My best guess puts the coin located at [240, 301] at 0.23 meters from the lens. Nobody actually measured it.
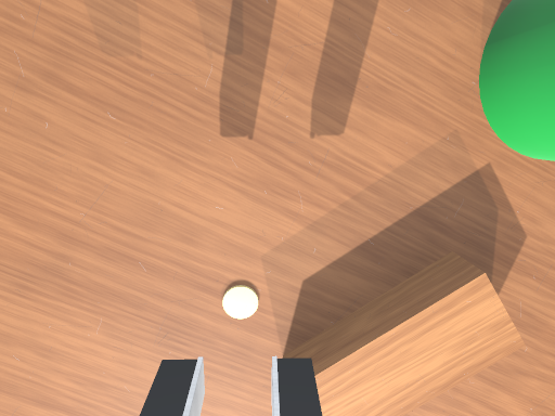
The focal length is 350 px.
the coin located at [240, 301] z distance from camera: 0.198 meters
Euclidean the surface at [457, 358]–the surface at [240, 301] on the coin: 0.119 meters
